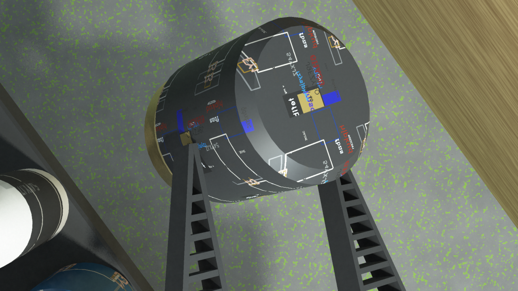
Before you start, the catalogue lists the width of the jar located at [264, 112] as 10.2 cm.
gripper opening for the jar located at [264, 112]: 10.2 cm.
